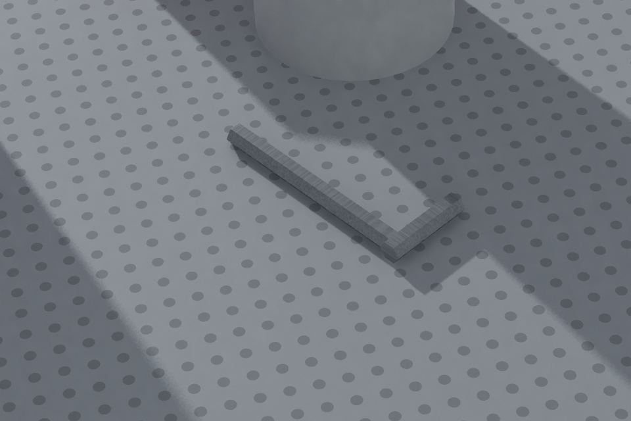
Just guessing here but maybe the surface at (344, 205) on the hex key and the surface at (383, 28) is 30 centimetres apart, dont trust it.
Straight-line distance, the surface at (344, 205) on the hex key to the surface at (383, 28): 7.7 centimetres.
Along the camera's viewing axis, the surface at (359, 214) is 60.7 centimetres out.
